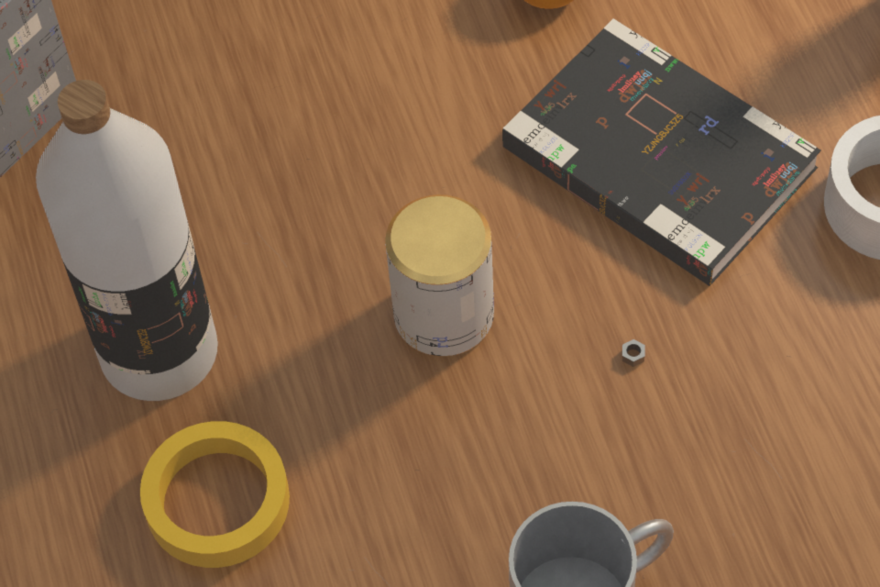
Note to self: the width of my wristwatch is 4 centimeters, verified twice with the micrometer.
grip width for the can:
7 centimeters
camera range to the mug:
148 centimeters
